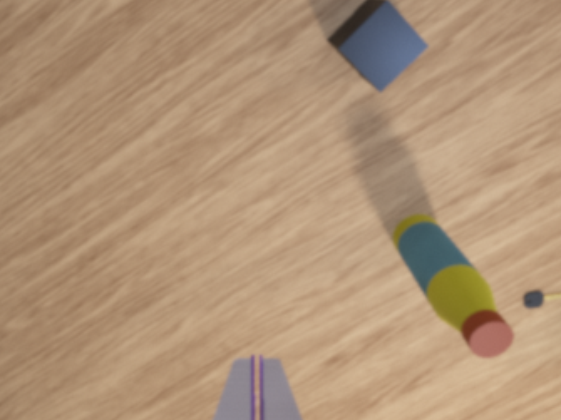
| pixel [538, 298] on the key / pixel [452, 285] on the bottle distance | 19.6 cm |
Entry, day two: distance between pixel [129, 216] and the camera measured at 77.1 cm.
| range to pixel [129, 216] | 77.1 cm |
